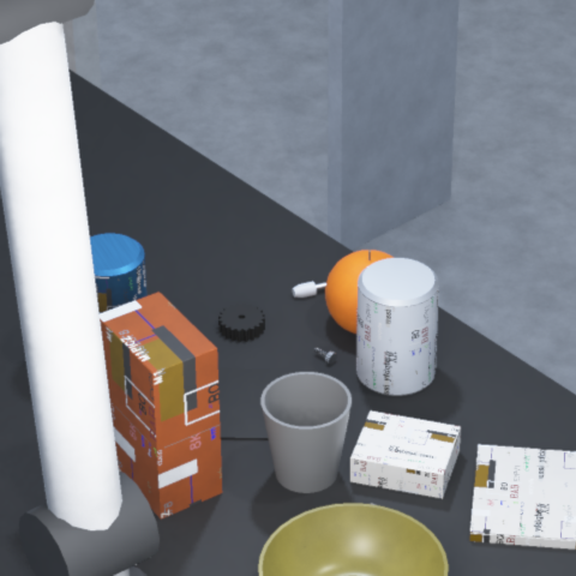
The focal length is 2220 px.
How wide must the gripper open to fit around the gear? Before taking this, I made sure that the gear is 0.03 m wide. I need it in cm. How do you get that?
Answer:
True span ≈ 3.0 cm (from the question)
So the width is 3.0 cm.
